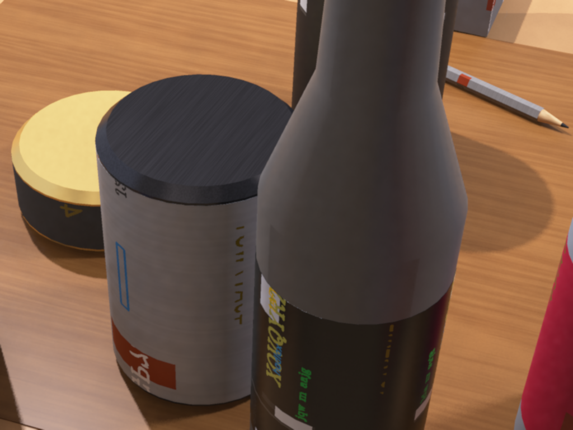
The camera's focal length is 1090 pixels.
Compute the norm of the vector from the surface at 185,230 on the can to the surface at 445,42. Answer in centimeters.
Approximately 19.1 cm
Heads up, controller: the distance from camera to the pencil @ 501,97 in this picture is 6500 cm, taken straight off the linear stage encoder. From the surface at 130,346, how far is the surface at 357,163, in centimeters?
Approximately 16.7 cm
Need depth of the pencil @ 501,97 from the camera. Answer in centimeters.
It looks closer to 58.6 cm, so I'd double-check that 6500 cm.
